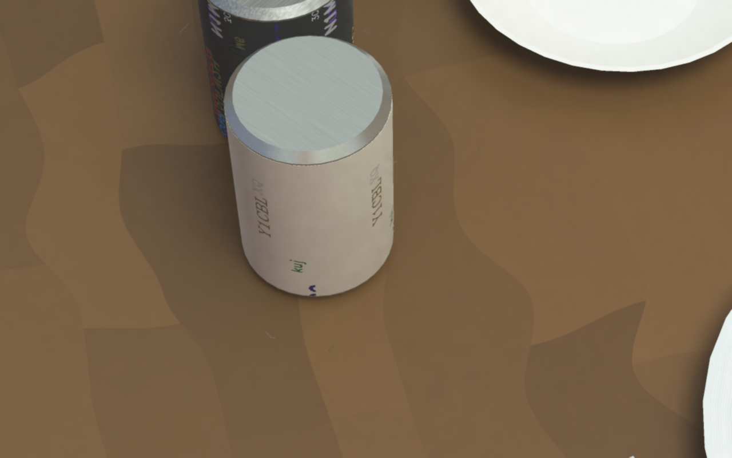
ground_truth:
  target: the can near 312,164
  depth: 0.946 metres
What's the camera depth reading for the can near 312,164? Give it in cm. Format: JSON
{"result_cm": 94.6}
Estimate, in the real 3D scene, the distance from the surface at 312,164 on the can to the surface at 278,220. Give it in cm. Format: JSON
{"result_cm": 6.1}
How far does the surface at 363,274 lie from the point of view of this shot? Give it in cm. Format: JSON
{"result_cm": 105.1}
